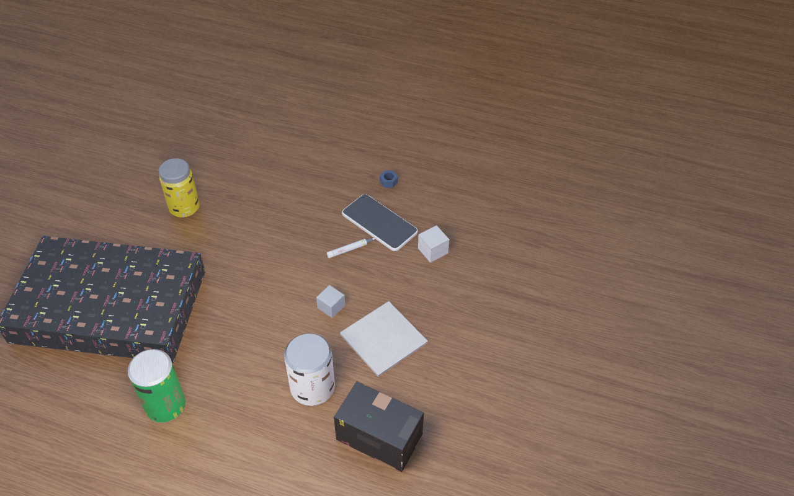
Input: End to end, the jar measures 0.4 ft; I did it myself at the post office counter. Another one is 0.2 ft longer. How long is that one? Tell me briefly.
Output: Going by the figure you gave, it's 0.6 ft.
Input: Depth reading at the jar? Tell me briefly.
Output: Measured from the camera, the jar is 5.4 ft away.
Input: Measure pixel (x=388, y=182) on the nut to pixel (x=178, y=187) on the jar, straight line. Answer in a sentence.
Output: Taking depth into account, pixel (x=388, y=182) on the nut and pixel (x=178, y=187) on the jar are 1.4 ft apart.
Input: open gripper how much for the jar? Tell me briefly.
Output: The width across the jar works out to 0.2 ft.
